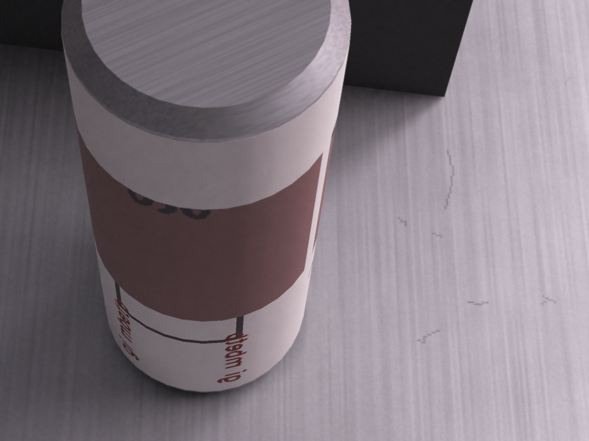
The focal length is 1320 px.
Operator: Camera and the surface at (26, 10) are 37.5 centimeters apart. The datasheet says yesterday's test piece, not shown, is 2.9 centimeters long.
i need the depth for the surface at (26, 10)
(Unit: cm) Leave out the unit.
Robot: 37.5
